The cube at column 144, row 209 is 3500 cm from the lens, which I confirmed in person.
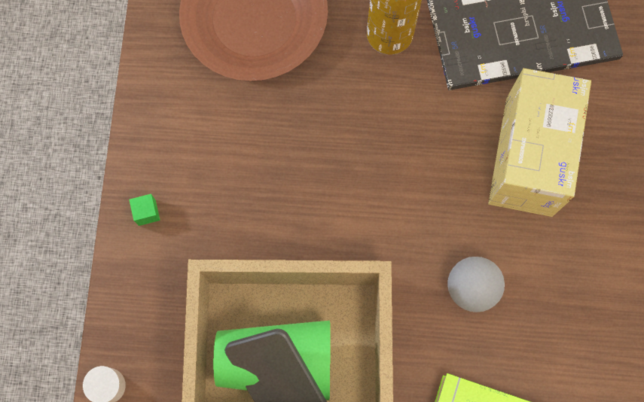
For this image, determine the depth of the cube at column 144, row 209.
That 3500 cm doesn't fit this picture. I'd estimate 88 cm.

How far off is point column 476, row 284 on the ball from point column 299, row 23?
About 36.1 cm.

